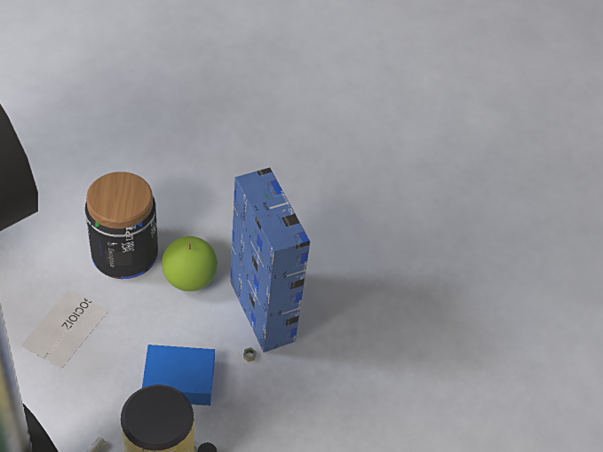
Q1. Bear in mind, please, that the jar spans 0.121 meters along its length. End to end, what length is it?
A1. 0.121 meters.

